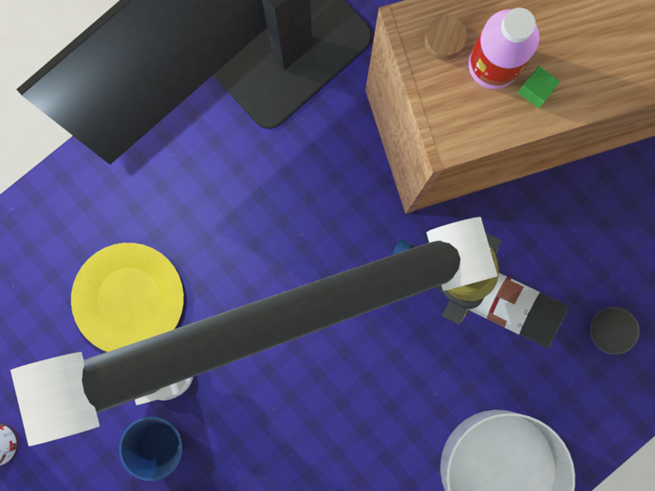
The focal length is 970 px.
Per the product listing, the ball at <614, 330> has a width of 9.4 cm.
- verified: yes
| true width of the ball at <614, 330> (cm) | 9.4 |
